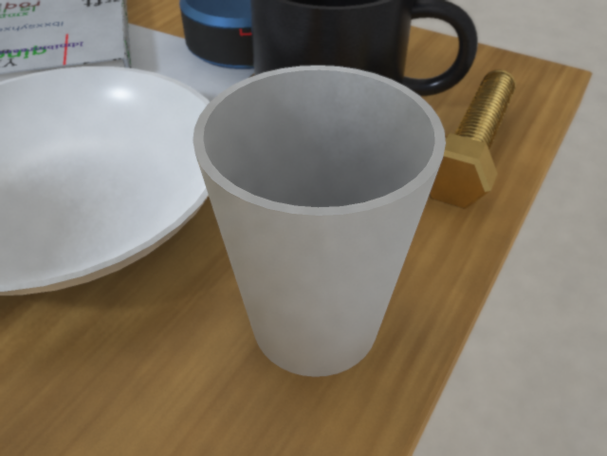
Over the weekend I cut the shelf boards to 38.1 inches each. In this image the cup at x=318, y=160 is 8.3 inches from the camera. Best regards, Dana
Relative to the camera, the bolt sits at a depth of 10.2 inches.
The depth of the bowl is 11.5 inches.
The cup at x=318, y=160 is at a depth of 8.3 inches.
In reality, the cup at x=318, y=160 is 2.6 inches wide.
